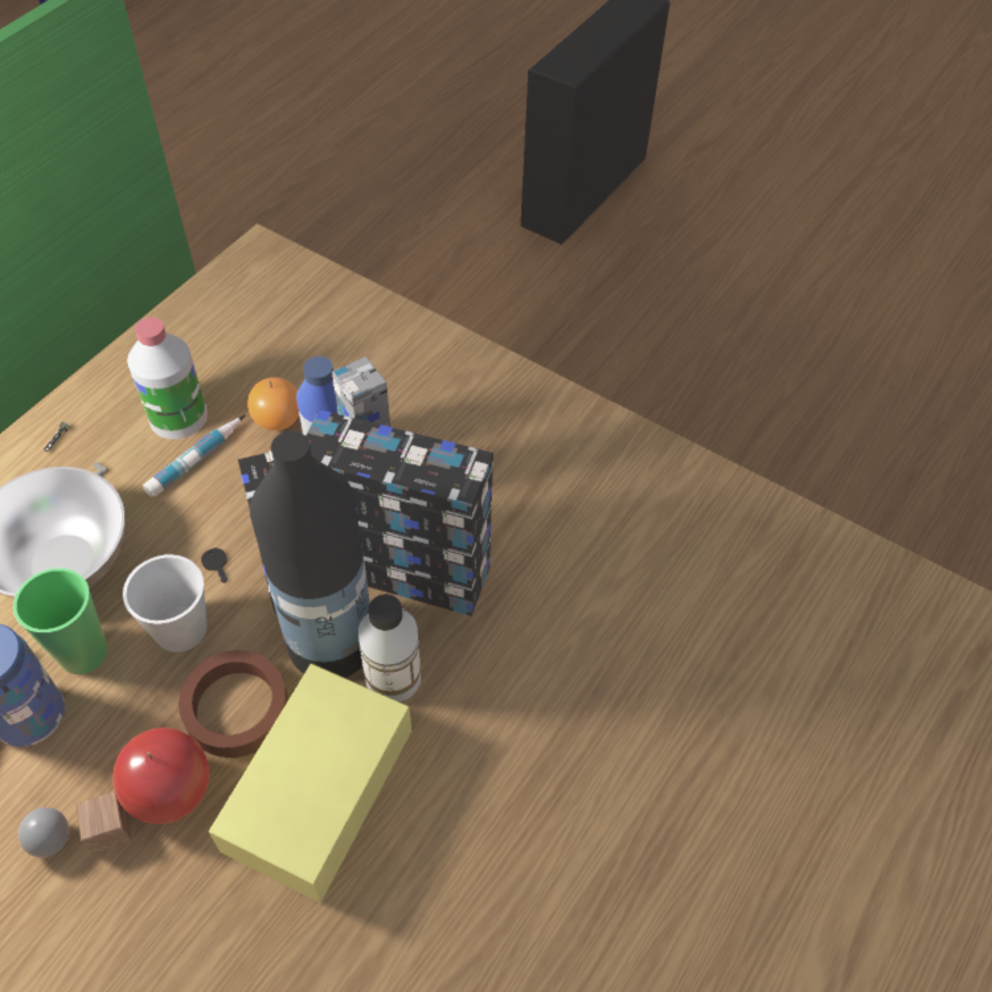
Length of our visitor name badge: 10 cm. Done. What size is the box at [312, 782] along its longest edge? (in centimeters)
18.1
